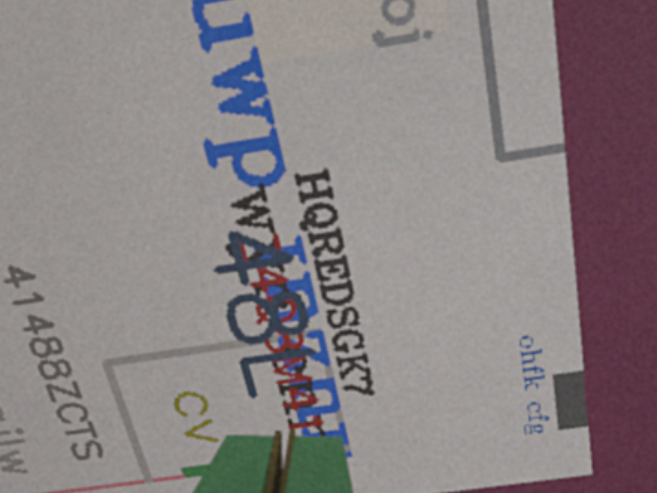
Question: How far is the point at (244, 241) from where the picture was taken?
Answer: ~6 inches

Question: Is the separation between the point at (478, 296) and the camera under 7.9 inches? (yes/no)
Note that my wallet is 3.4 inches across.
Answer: Yes

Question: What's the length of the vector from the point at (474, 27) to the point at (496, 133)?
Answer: ~0.7 inches

